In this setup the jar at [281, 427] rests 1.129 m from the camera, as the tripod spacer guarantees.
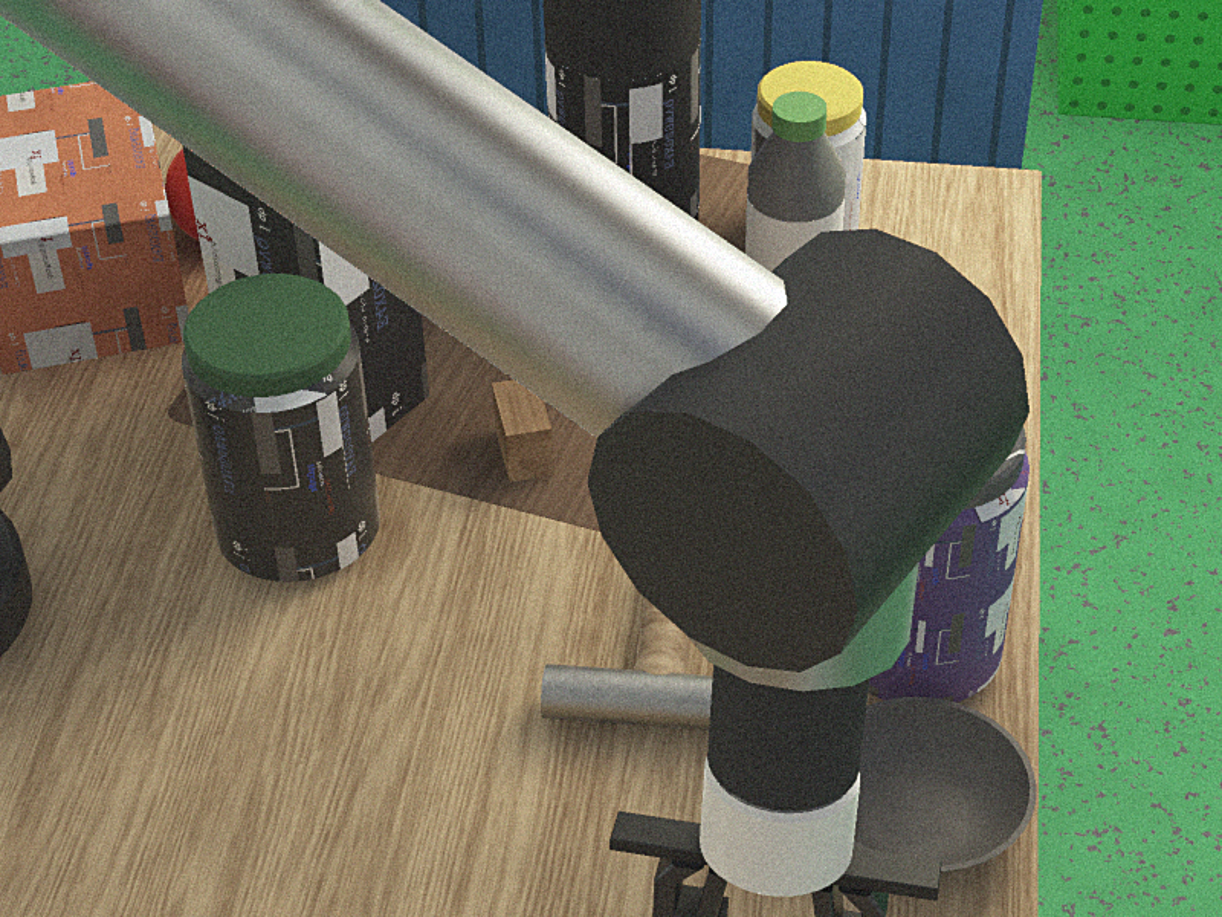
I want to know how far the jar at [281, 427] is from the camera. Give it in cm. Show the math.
Distance ≈ 112.9 cm, as given
Answer: 112.9 cm
